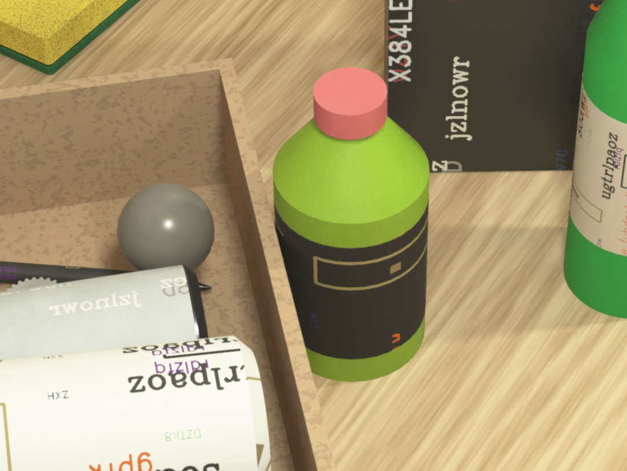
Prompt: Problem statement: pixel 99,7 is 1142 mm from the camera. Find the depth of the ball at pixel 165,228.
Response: Roughly 925 mm.

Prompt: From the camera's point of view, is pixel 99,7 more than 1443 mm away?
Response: No.

